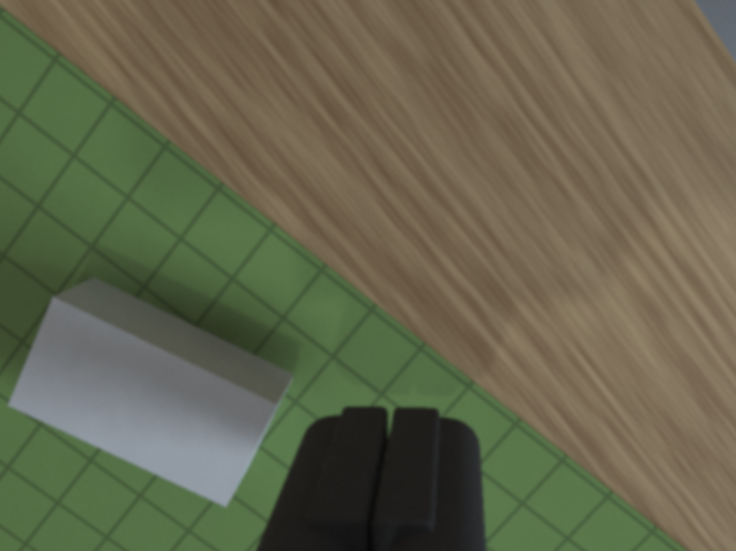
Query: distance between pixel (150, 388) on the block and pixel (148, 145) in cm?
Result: 4.4 centimeters.
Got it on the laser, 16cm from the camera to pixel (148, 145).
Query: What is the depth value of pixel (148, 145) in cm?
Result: 16 centimeters.
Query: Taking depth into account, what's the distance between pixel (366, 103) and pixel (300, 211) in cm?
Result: 2.4 centimeters.
